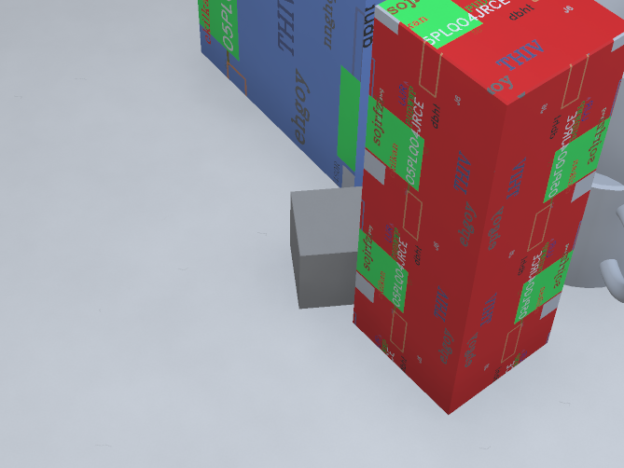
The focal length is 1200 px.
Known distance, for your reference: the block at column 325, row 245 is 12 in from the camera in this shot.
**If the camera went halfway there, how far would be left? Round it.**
6 in

